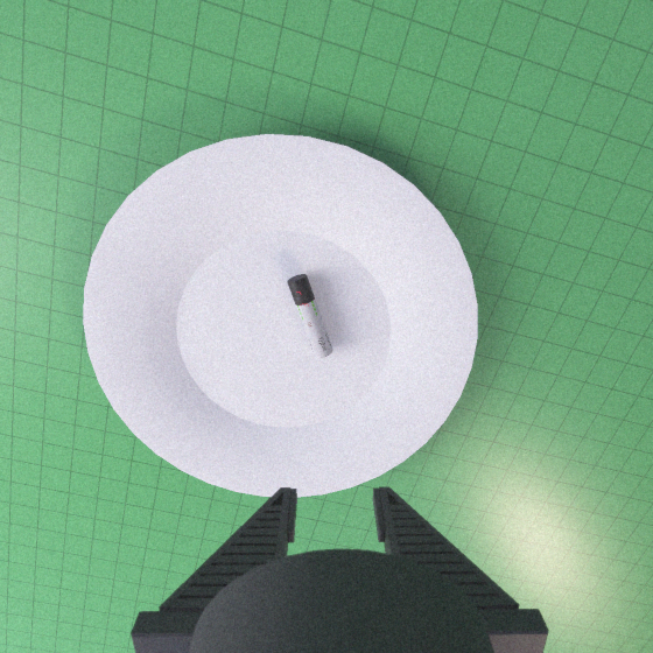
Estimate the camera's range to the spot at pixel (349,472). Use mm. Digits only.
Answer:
269
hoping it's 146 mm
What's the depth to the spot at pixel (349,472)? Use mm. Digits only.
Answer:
269
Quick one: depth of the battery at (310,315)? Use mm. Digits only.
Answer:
230
